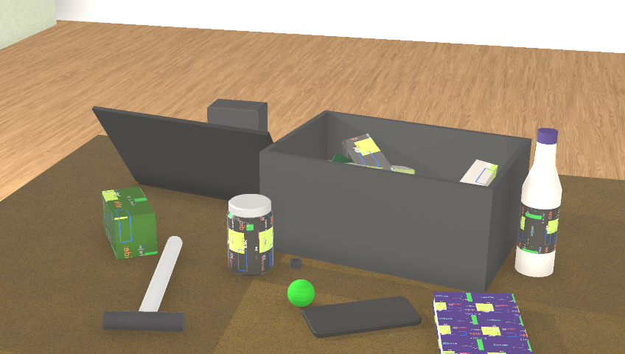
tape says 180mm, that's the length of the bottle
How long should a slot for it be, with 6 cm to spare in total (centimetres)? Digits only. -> 24
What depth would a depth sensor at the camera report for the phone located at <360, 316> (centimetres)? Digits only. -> 102
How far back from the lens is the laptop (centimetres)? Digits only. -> 128
